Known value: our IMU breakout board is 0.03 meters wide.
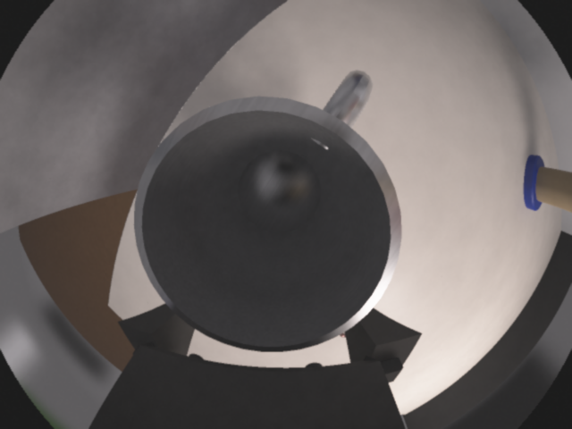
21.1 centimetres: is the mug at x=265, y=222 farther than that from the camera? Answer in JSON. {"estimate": false}
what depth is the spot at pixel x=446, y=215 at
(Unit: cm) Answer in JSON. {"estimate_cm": 14.7}
